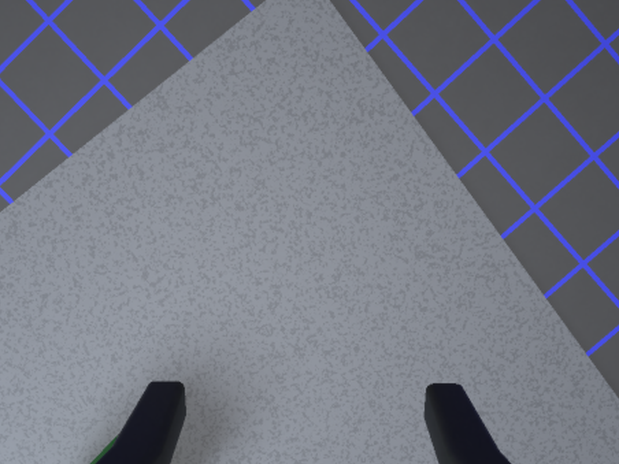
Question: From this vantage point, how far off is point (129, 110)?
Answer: It's about 0.239m away.

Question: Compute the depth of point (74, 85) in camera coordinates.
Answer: Maybe 0.238m.

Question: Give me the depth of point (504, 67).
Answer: Somewhere near 0.241m.

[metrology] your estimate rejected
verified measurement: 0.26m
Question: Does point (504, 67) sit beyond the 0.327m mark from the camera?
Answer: nope

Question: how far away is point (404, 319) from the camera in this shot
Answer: 0.269m.

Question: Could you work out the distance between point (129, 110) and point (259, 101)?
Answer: 0.054m

